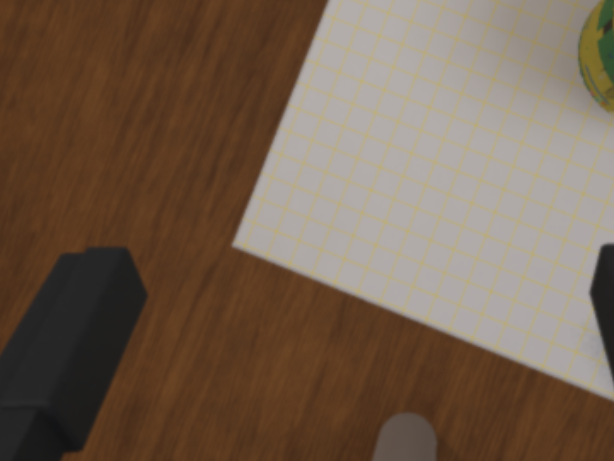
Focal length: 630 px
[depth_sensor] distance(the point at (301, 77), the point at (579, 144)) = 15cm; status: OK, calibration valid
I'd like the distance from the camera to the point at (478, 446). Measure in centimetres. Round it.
100cm
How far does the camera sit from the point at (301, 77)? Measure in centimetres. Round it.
33cm
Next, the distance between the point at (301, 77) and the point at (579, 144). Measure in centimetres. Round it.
15cm
